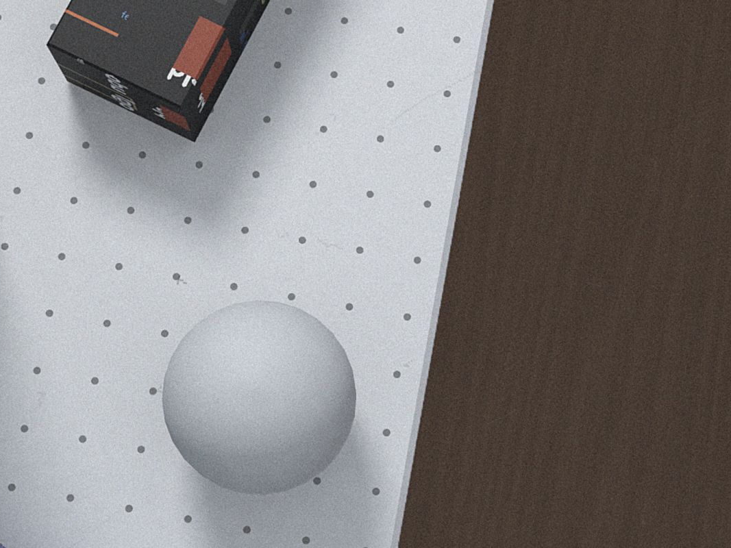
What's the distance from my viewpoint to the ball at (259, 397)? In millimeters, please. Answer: about 525 mm
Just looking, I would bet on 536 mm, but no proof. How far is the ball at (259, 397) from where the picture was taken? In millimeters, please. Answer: about 525 mm
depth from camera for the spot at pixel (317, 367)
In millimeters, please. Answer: about 534 mm
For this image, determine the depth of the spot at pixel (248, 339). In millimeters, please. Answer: about 532 mm
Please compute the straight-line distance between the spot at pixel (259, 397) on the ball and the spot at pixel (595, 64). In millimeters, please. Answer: about 1047 mm
